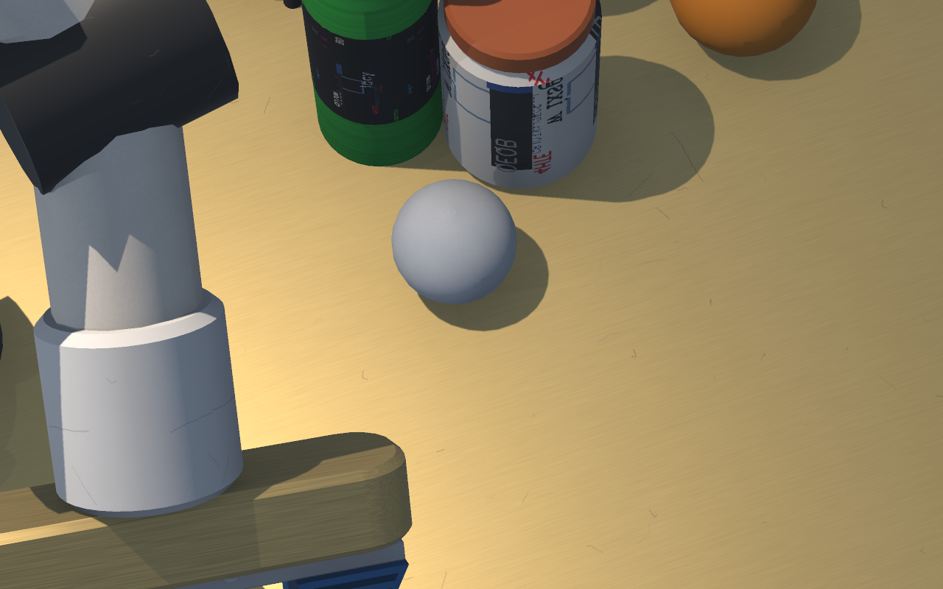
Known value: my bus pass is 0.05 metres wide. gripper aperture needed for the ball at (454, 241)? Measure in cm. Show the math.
Distance ≈ 122.1 cm
Edge pixels: (393, 249), (515, 233)
Apparent size = √((515 − 393)² + (249 − 233)²) = 123 px
Focal length ≈ 2730 px
Actual size = distance × apparent size ÷ focal length = 122.1 × 123 ÷ 2730 = 5.5 cm
